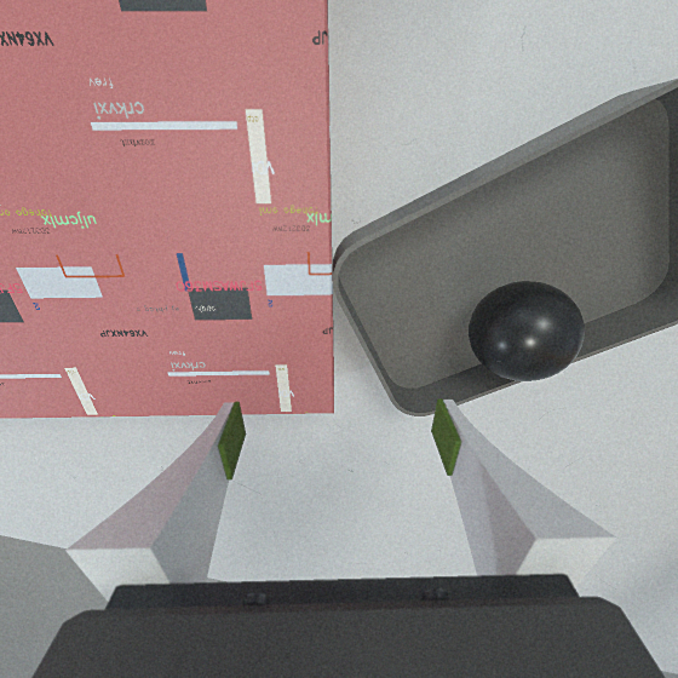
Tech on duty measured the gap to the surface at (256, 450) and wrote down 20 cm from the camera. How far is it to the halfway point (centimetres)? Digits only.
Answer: 10
